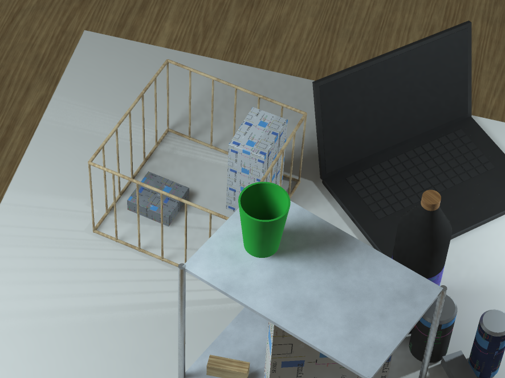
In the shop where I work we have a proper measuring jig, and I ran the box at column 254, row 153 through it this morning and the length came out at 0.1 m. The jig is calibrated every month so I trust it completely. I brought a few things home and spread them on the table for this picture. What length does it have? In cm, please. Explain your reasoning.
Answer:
True size = 10.0 cm (as stated)
Answer: 10.0 cm
